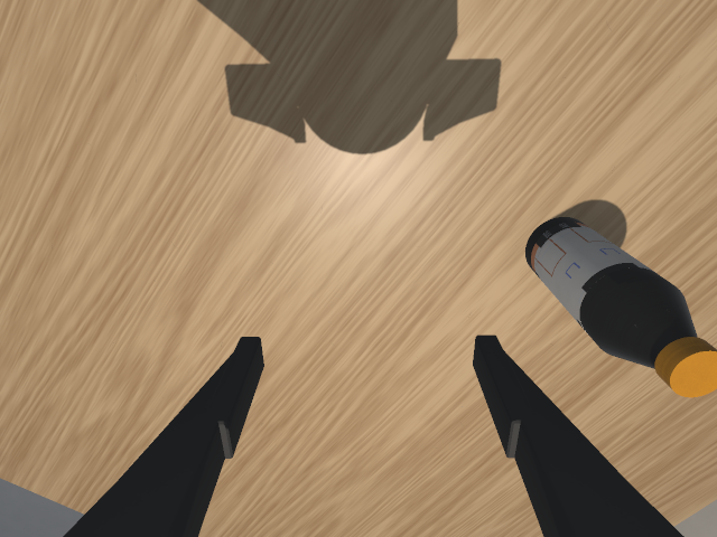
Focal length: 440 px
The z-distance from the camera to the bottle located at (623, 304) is 264 mm.
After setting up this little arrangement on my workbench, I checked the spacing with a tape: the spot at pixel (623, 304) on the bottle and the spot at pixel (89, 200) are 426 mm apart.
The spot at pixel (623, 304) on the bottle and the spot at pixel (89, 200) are 426 mm apart.
